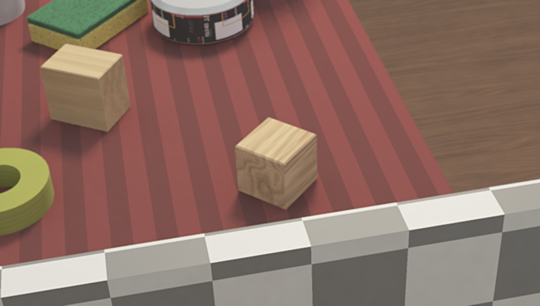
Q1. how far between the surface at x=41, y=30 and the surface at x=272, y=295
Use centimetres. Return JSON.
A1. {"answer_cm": 43}

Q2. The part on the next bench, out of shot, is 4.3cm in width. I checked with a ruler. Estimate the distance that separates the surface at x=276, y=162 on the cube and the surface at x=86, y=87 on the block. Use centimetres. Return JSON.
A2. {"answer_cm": 16}

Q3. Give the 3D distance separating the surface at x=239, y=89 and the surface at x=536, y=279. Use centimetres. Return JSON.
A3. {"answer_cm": 33}

